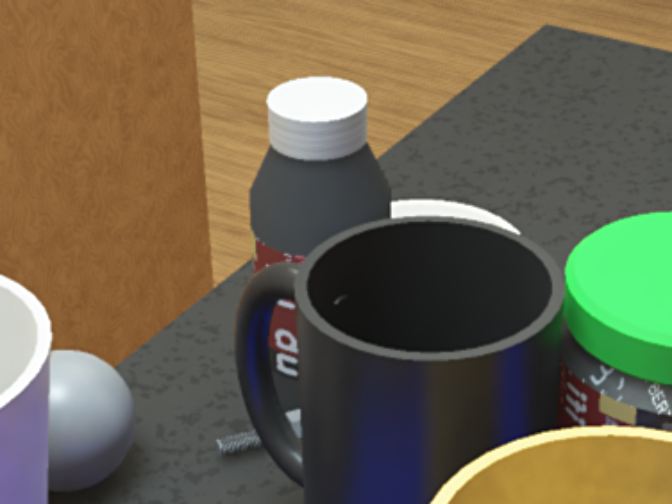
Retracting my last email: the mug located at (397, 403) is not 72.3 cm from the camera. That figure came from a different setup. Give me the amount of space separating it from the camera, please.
37.5 cm.
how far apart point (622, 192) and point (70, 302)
37.1 cm.
